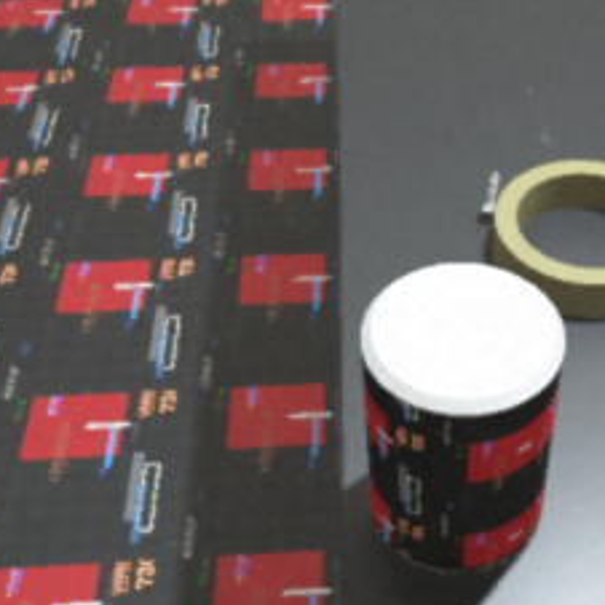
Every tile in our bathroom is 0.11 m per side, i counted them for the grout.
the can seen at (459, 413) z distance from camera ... 0.369 m
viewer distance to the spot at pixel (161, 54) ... 1.871 m
